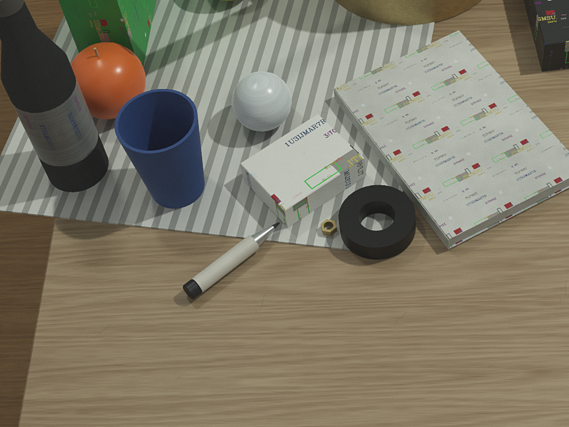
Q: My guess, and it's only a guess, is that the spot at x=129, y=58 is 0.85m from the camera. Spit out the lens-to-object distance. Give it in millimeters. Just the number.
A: 1040
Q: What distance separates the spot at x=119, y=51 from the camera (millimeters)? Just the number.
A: 1038
